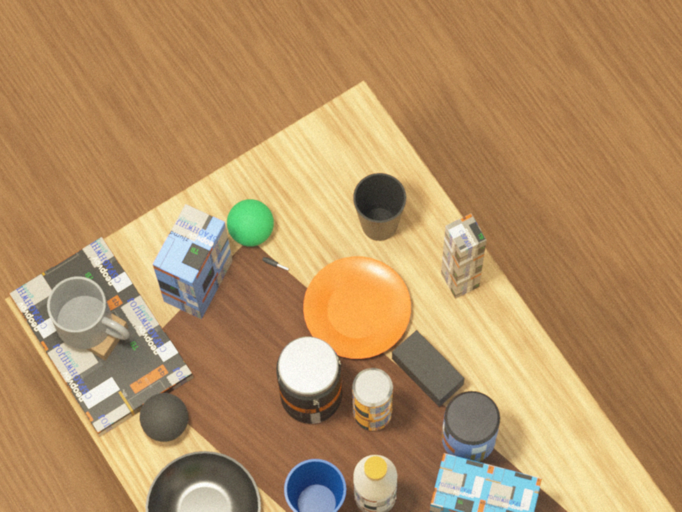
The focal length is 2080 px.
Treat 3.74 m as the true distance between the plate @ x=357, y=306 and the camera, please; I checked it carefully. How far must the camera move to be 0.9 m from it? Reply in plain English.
That would be 2.84 m.
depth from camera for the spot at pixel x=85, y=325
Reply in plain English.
It's 3.67 m away.
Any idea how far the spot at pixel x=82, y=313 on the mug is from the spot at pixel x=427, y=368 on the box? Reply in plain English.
I get 0.62 m.
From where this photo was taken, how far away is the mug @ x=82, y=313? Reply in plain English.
The camera is 3.68 m from the mug @ x=82, y=313.
